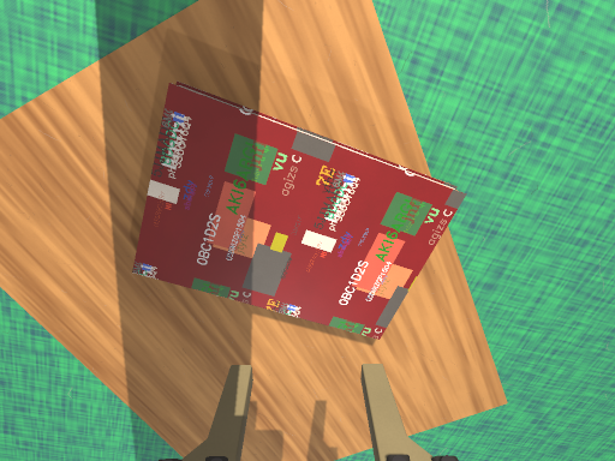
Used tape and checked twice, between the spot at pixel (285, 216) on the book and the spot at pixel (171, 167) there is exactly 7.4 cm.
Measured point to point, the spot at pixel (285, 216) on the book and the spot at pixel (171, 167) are 7.4 cm apart.
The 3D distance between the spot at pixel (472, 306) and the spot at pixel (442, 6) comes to 21.1 cm.
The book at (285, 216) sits 22.7 cm from the camera.
